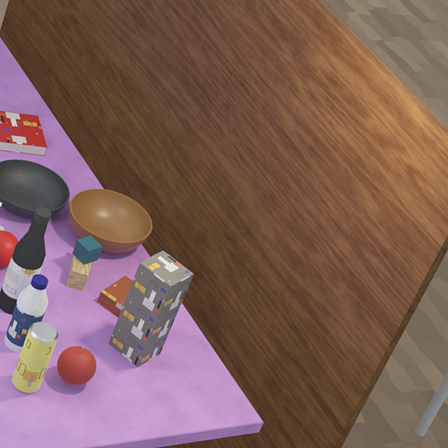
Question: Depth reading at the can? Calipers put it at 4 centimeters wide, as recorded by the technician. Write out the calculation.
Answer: True size: about 4.0 cm (as stated)
Edge pixels: (20, 352), (48, 362)
Apparent size = sqrt((48 - 20)^2 + (362 - 352)^2) = 30 px
Focal length: about 1540 px
Distance = focal length * true size / apparent size = 1540 * 4.0 / 30 = 205.3 cm
